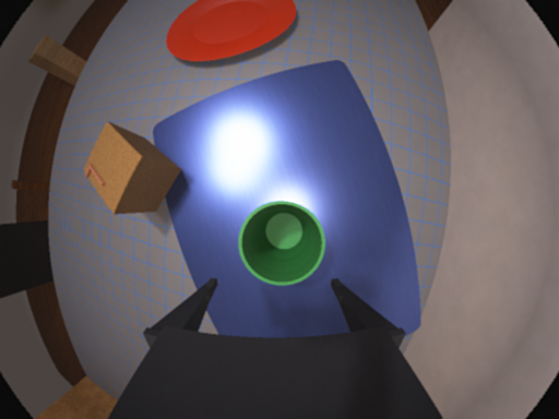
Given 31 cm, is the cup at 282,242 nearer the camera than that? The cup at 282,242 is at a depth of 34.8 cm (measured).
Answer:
No
